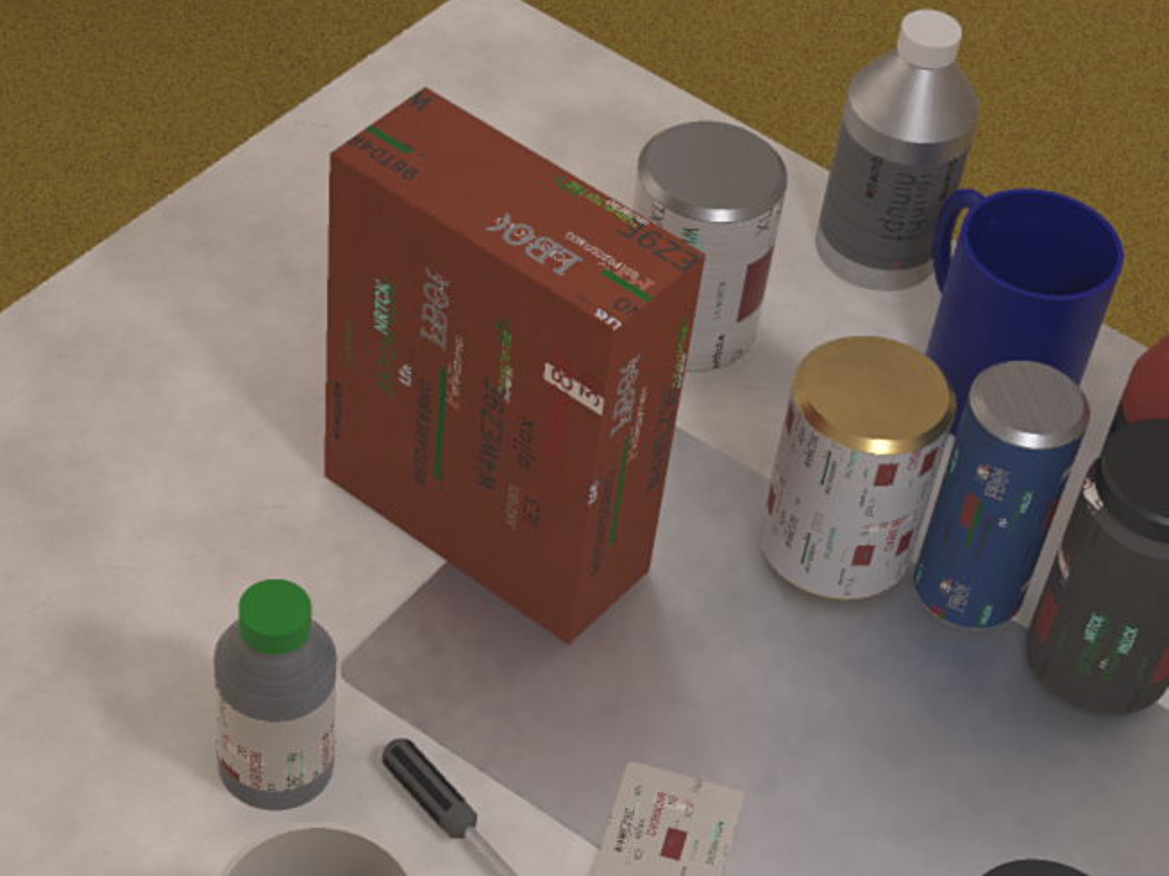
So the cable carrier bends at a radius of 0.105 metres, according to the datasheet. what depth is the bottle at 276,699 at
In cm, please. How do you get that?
Real size ≈ 5.0 cm
Edges: (215, 694), (335, 694)
Apparent size = 335 - 215 = 120 px
Focal length ≈ 2440 px
Depth = focal length · real size / apparent size = 2440 · 5.0 / 120 = 101.7 cm
